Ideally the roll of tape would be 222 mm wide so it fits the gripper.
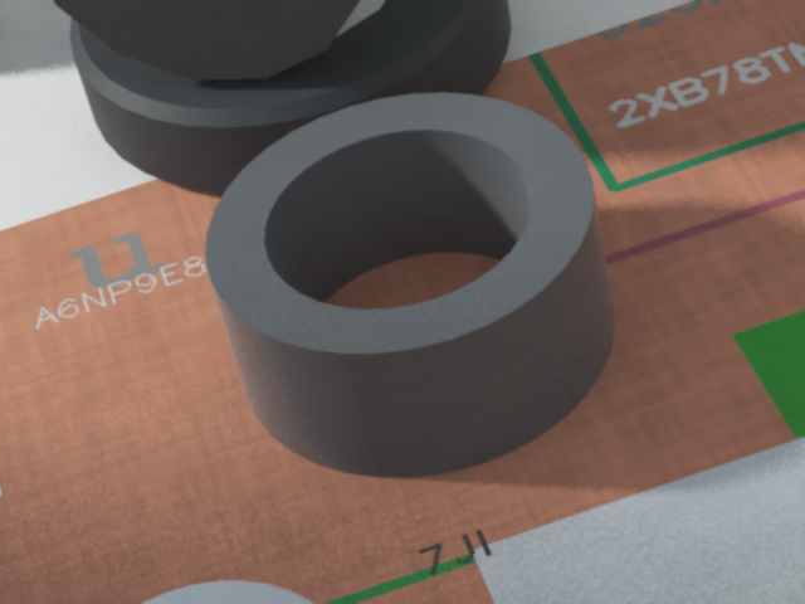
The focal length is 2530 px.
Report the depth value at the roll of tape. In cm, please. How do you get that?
Physical size ≈ 10.7 cm
Endpoints: (227, 332), (601, 238)
Size in the image = sqrt((601 - 227)^2 + (332 - 238)^2) = 386 px
Distance = focal length * physical size / size in the image = 2530 * 10.7 / 386 = 70.1 cm
